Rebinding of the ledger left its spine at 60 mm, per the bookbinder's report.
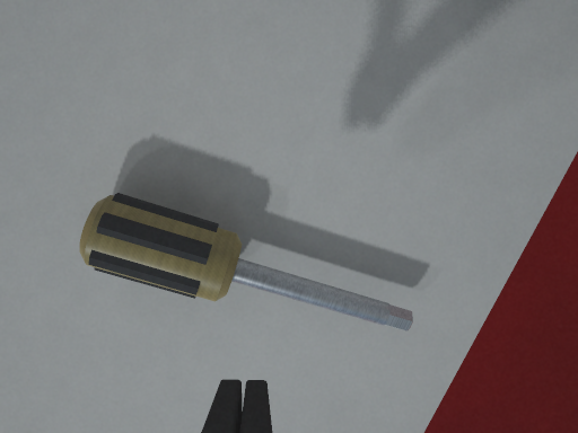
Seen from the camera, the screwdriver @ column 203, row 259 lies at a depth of 151 mm.
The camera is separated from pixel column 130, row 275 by 152 mm.
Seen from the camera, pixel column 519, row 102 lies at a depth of 162 mm.
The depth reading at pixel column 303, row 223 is 176 mm.
